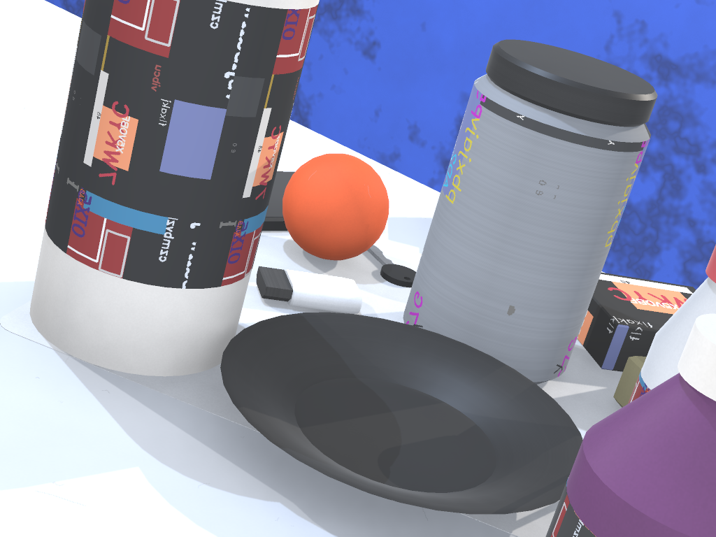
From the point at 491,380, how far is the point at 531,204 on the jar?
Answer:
~7.9 centimeters
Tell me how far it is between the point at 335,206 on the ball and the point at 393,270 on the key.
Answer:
~5.7 centimeters
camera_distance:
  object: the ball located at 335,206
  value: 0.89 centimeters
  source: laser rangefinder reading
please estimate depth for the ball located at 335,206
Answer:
Roughly 63.2 centimeters. The 0.89 centimeters figure must have the wrong number or unit.
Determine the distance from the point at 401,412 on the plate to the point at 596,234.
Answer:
~12 centimeters
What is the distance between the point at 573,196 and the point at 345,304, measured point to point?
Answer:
~12.7 centimeters
